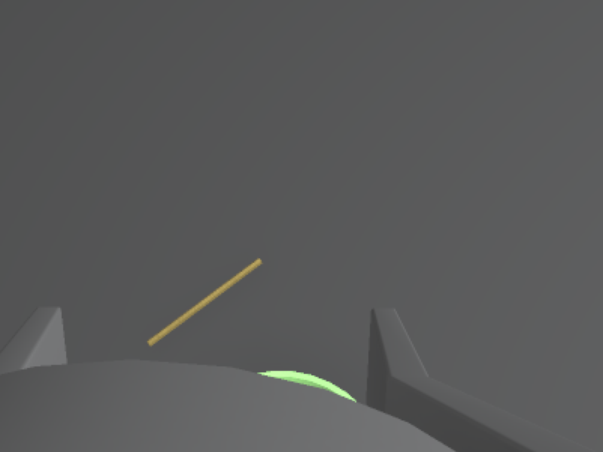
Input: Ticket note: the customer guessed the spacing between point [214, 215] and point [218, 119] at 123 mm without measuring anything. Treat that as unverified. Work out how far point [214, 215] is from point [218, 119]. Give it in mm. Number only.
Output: 62
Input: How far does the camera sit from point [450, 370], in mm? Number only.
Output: 408
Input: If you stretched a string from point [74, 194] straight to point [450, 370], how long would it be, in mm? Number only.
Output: 239
